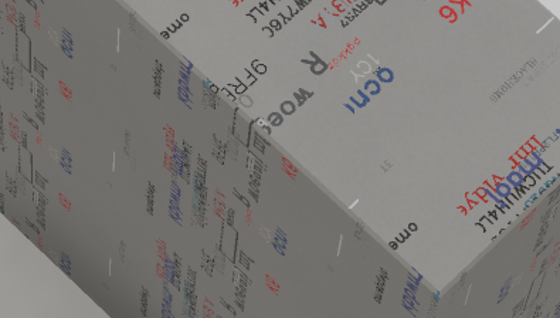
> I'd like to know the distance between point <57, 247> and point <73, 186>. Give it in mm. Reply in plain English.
A string stretched from point <57, 247> to point <73, 186> would measure 46 mm.
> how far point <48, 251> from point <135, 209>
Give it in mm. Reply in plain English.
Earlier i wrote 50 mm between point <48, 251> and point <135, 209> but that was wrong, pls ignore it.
The 3D distance between point <48, 251> and point <135, 209> comes to 78 mm.
